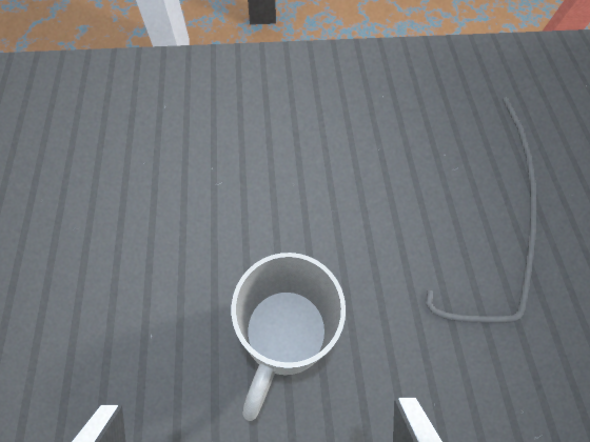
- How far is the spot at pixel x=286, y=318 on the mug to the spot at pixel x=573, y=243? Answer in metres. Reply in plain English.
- That's roughly 0.305 meters.
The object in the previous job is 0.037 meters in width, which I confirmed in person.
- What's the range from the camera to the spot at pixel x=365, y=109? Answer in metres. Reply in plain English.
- The depth is 0.457 meters.
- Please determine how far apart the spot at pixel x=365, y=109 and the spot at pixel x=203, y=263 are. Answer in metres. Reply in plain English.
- About 0.26 meters, straight-line.
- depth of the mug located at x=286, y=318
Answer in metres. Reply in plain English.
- Around 0.349 meters.
